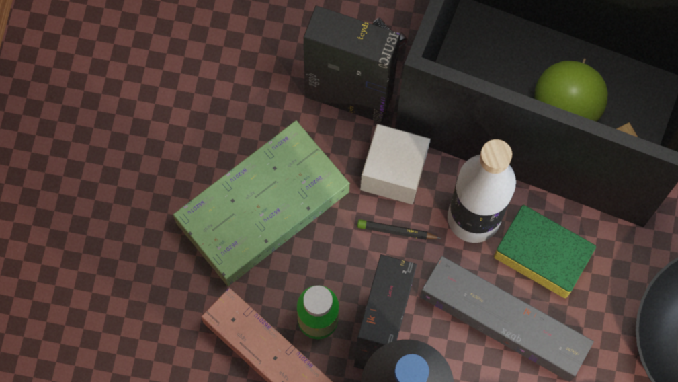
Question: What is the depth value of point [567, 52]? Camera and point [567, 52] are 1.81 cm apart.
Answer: I think there's been a mix-up: it looks like 1.81 meters, not 1.81 cm.

